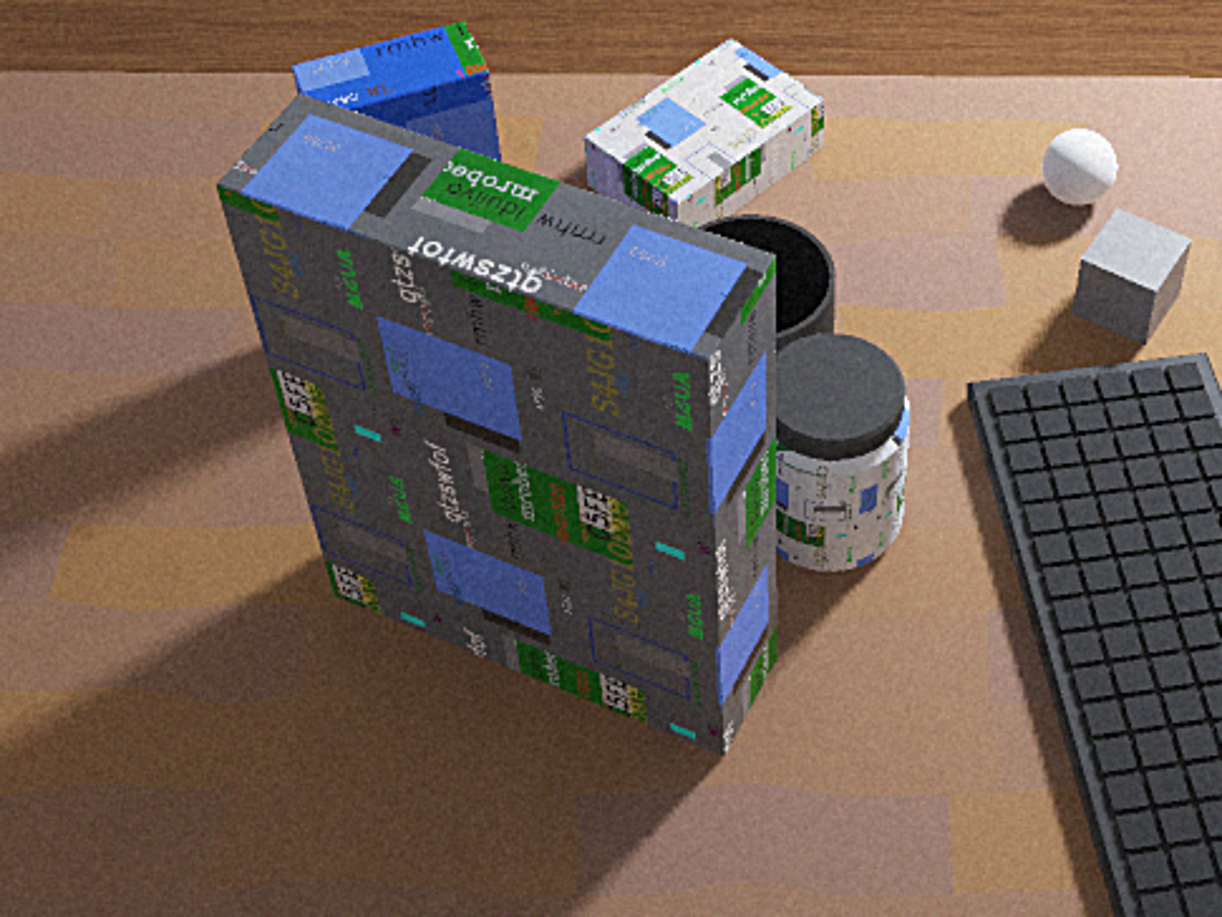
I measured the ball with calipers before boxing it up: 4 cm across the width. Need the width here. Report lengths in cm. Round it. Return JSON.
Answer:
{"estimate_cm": 4}
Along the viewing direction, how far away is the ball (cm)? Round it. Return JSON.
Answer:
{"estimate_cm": 114}
